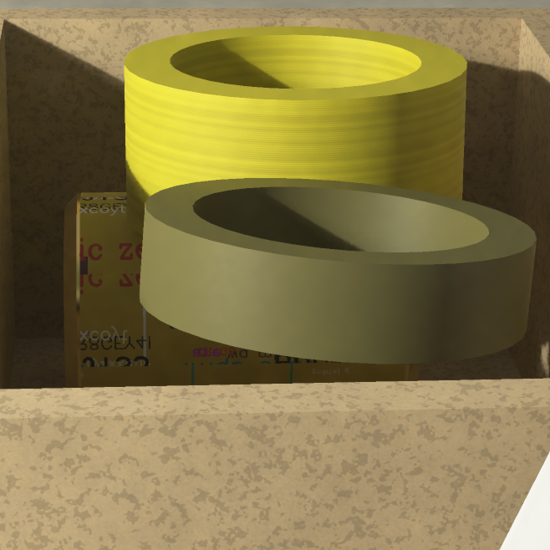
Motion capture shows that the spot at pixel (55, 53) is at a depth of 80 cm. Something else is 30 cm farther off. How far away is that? Going by the figure you gave, it's 110 cm.
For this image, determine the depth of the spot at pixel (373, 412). The camera is 47.8 cm from the spot at pixel (373, 412).
